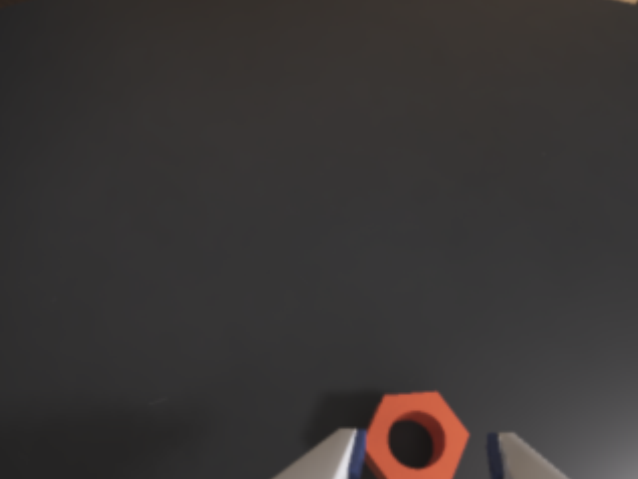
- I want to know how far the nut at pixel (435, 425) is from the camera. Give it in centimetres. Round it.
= 17
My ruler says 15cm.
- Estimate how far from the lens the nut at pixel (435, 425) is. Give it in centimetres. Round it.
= 15
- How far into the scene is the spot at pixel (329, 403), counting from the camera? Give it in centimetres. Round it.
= 16
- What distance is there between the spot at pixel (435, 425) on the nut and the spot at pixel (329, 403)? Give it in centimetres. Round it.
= 4
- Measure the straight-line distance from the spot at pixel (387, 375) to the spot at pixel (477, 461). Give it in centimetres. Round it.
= 4
